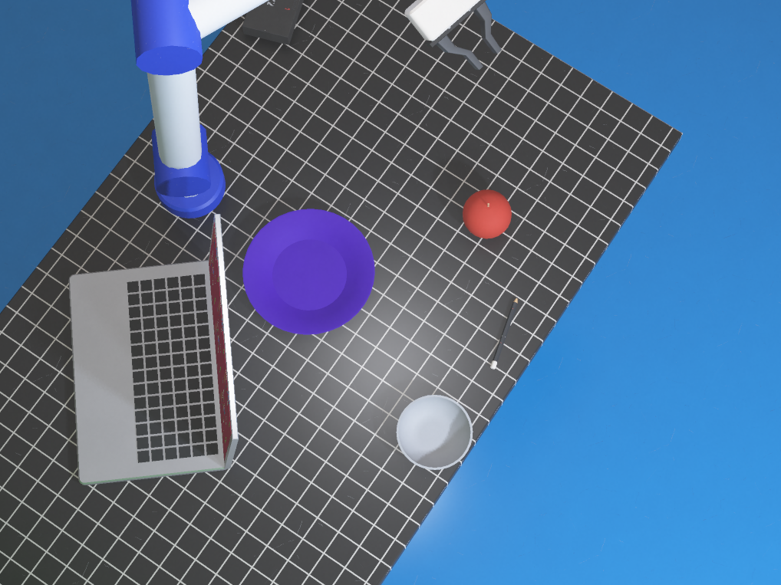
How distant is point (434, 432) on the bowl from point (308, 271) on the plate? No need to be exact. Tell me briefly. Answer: roughly 30 cm
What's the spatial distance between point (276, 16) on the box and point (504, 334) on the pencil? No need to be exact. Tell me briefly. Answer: Looks like 59 cm.
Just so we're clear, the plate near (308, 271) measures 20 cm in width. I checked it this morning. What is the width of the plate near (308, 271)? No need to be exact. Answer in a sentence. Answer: No need to estimate: it's 20 cm.
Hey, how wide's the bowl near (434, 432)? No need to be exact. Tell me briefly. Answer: 11 cm
